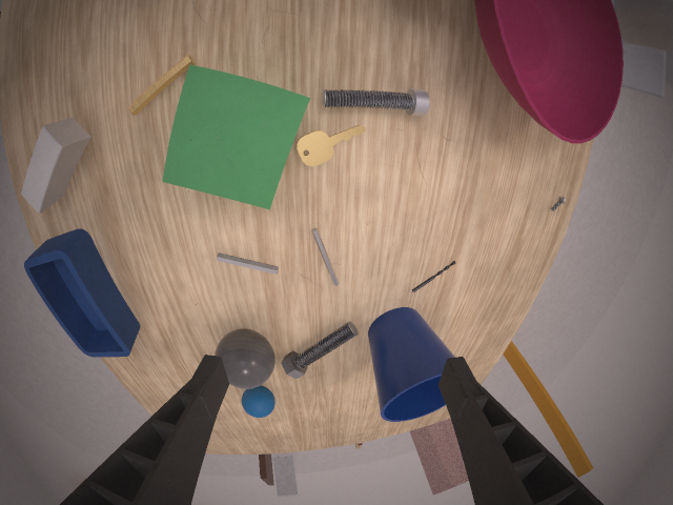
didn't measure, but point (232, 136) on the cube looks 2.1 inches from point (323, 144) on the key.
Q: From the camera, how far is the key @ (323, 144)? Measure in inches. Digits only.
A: 6.7
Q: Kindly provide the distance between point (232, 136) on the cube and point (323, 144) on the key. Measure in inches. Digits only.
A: 2.9
